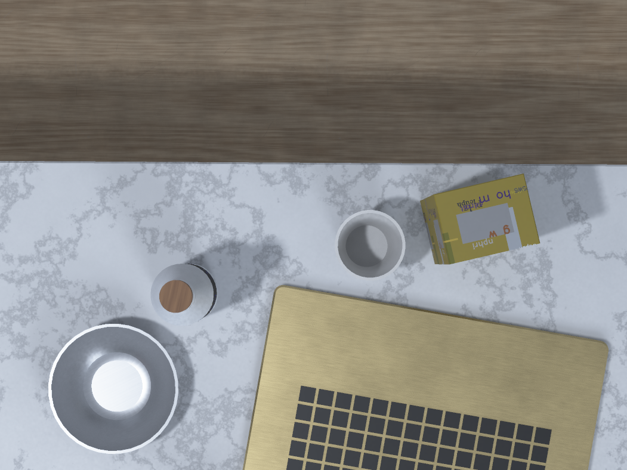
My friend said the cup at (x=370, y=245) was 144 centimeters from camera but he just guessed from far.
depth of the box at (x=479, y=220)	169 centimeters
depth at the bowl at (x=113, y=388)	186 centimeters
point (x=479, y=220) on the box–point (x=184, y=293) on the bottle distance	29 centimeters
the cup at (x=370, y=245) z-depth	186 centimeters
